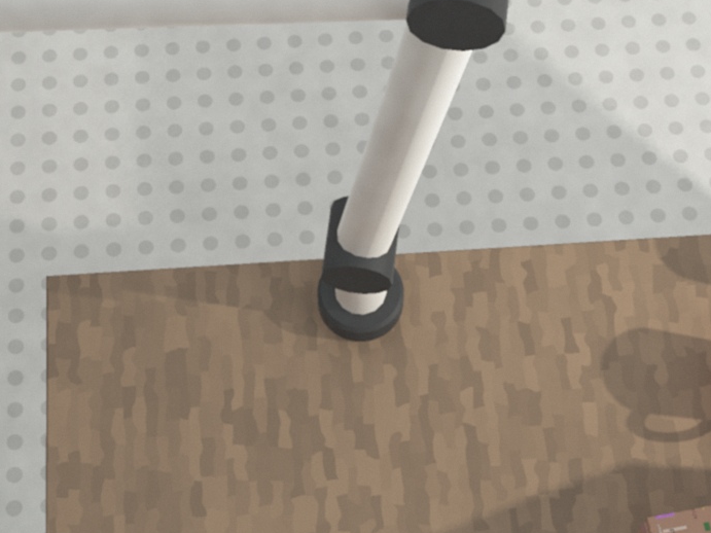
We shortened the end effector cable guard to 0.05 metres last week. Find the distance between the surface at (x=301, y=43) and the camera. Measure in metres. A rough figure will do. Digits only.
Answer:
2.8
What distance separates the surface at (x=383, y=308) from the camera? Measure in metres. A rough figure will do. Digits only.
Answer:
1.7
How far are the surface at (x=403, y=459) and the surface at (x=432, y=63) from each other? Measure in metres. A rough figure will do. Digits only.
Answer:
0.6
